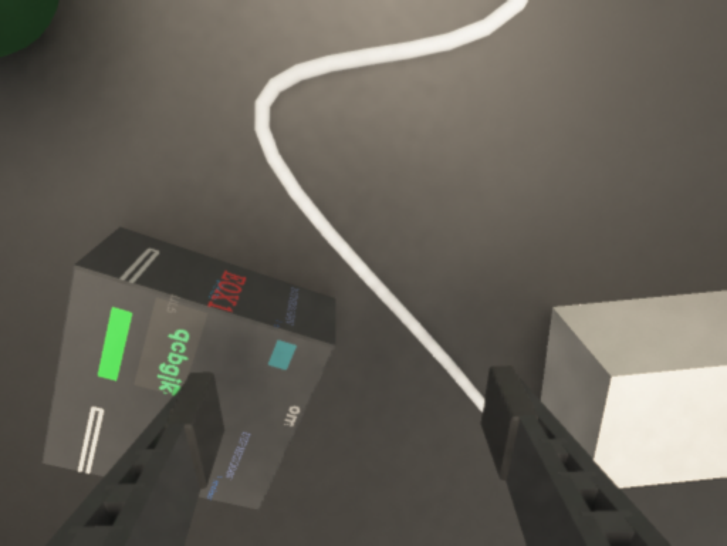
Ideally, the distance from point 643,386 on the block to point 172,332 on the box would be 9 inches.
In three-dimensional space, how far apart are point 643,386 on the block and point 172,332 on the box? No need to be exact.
about 6 inches

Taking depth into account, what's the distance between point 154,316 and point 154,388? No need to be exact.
about 1 inch

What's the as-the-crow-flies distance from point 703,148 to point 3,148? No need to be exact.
about 9 inches

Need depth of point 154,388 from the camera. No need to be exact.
about 6 inches

